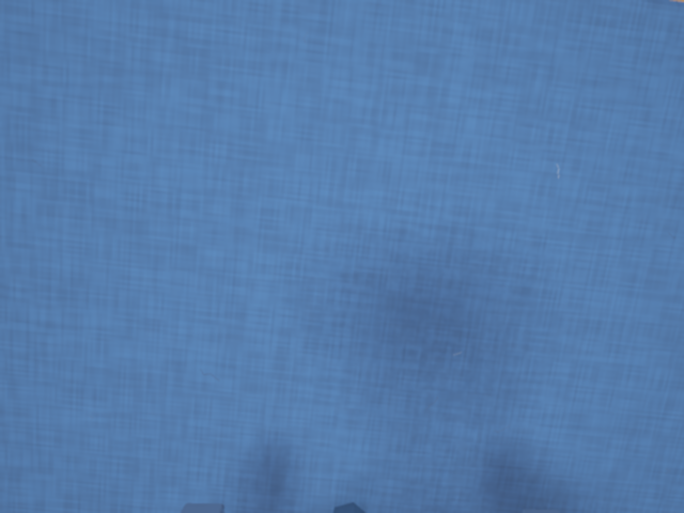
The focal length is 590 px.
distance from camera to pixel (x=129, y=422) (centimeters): 21
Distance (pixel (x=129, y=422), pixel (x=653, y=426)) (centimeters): 19
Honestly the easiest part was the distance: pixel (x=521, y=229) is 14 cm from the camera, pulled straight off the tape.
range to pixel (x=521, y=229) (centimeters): 14
